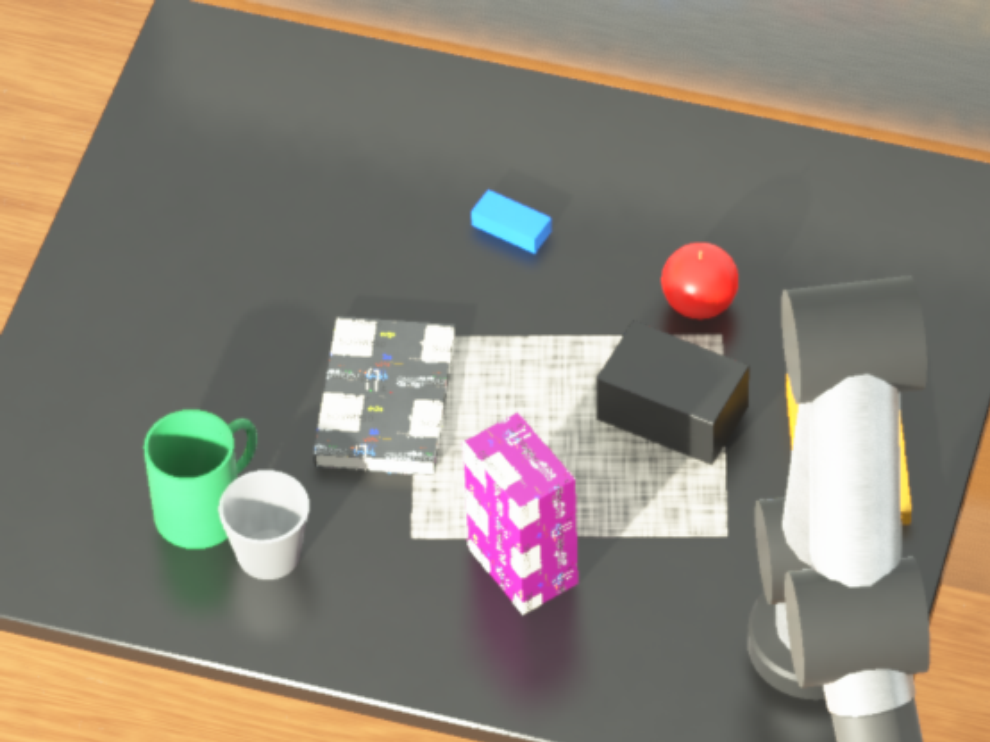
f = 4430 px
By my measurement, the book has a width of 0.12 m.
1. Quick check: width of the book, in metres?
0.12
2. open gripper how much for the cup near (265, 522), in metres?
0.08
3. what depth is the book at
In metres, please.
4.39
